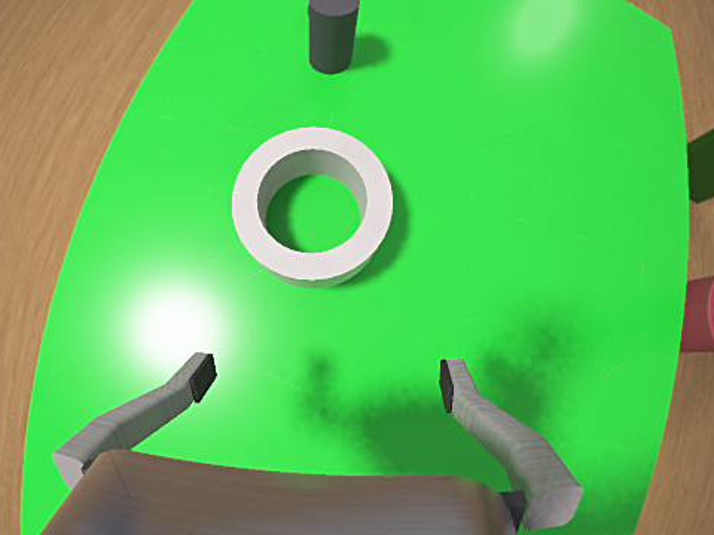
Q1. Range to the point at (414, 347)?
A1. It's roughly 31.8 cm from the lens.

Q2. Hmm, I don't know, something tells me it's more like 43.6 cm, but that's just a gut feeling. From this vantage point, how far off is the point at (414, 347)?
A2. Close to 31.8 cm.

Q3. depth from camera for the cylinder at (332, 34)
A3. It's roughly 29.7 cm from the lens.

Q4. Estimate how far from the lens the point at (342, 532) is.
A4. About 7.2 cm.

